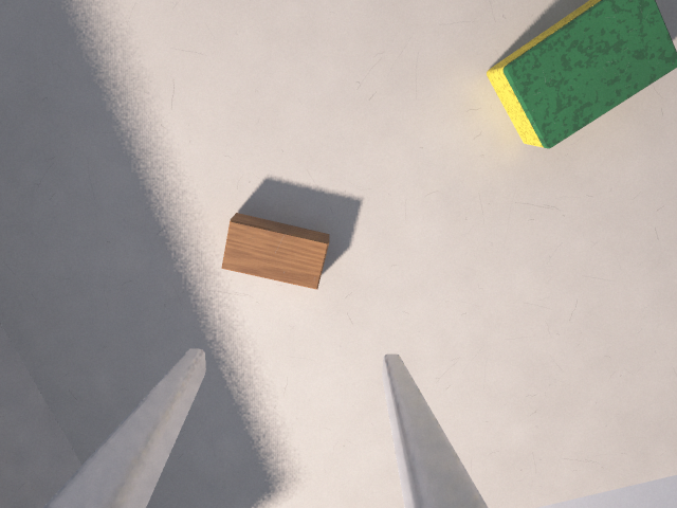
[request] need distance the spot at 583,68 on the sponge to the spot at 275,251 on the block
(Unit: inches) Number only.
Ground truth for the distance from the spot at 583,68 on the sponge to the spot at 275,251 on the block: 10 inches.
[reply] 10
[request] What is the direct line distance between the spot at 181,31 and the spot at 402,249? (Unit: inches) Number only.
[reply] 9.5
